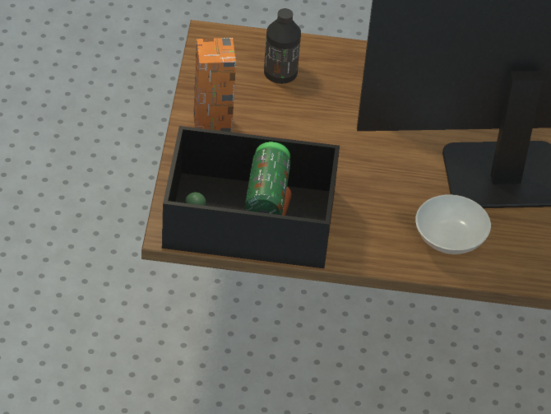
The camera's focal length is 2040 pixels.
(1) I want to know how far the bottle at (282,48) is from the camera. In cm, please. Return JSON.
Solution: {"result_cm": 398}
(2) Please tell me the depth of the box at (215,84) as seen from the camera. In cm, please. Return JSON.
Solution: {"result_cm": 382}
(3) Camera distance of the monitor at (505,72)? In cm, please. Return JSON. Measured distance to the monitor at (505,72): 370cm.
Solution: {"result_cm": 370}
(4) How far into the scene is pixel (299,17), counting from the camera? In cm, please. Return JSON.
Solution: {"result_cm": 519}
